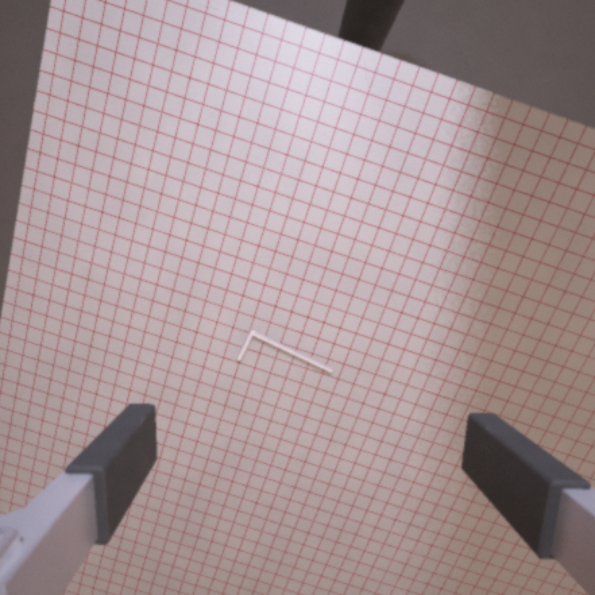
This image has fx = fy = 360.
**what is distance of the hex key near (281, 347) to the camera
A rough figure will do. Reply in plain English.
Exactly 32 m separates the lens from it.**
It looks closer to 32 centimetres, so I'd double-check that 32 m.

